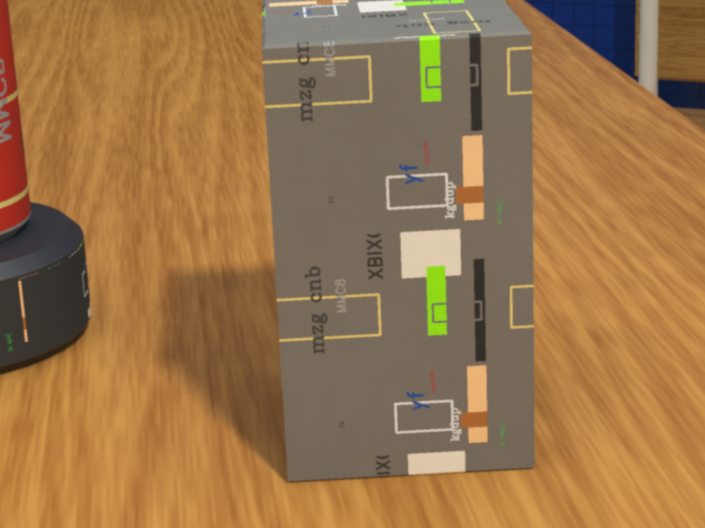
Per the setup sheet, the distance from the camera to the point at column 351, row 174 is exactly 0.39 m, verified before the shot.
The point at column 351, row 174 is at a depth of 0.39 m.
